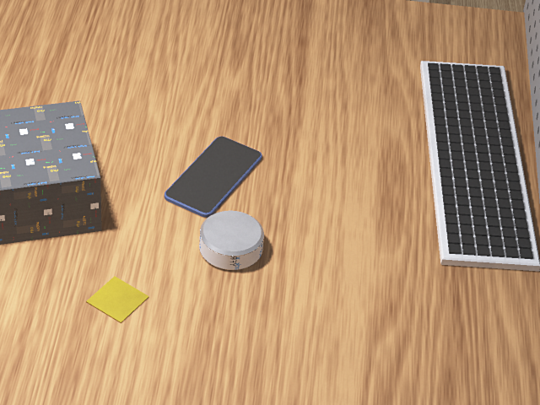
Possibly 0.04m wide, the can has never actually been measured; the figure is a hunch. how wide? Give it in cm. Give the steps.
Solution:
Distance ≈ 174.7 cm
Edges: (200, 240), (263, 240)
Size in pixels = 263 - 200 = 63 px
Focal length ≈ 1330 px
Physical size = distance · size in pixels / focal length = 174.7 · 63 / 1330 = 8.3 cm
